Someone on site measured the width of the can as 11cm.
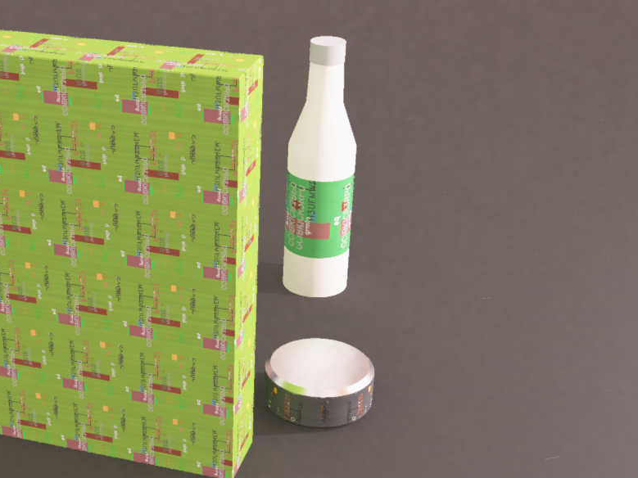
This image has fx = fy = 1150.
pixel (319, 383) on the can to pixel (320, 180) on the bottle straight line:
29.6cm.
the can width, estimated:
11cm.
